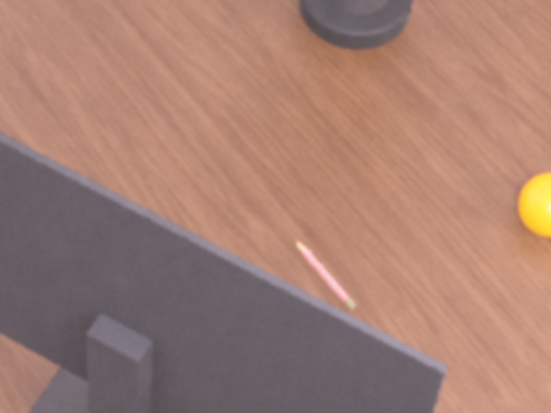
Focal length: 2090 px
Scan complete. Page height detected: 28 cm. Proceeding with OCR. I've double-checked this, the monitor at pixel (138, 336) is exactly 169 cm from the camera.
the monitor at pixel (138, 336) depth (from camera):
169 cm
